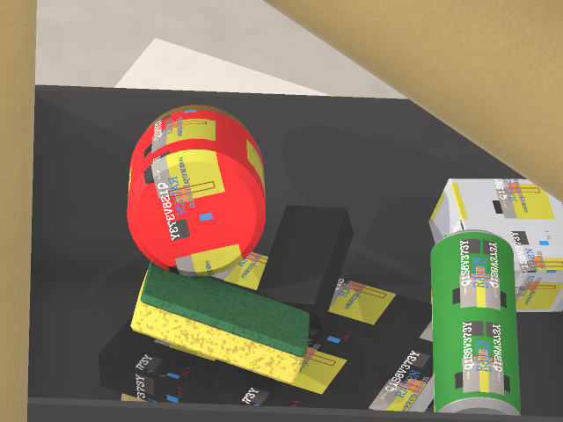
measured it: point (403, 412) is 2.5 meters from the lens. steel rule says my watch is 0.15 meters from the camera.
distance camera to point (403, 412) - 2.5 meters
